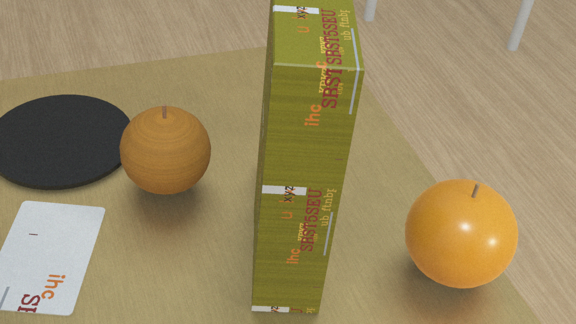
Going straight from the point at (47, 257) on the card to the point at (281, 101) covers 203 mm.
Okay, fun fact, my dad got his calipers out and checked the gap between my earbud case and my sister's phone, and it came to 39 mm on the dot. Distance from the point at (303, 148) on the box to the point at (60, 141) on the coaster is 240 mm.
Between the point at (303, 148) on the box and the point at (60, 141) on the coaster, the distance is 240 mm.
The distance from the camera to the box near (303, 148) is 334 mm.
